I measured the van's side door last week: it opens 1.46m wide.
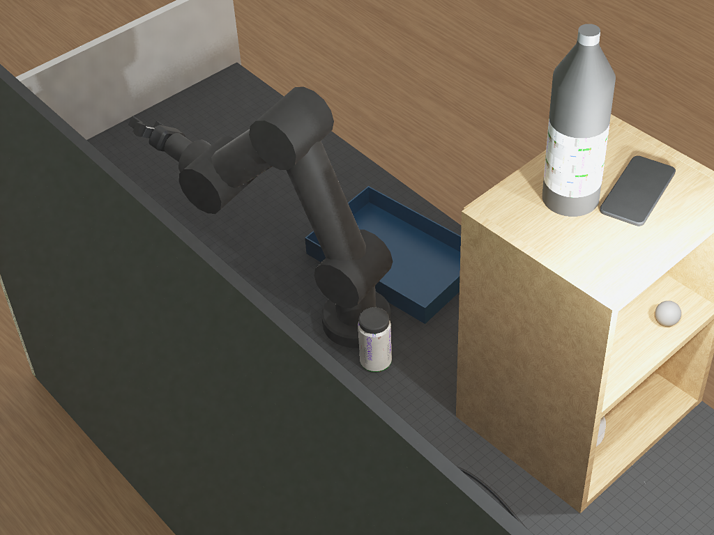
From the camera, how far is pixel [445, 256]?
~2.59m
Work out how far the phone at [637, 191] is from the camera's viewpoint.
~1.94m
